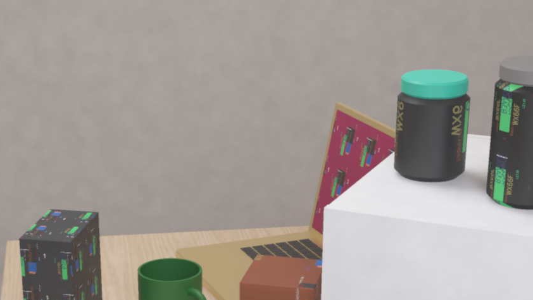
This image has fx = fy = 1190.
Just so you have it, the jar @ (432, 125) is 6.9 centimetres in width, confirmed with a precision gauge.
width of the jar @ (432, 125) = 6.9 centimetres
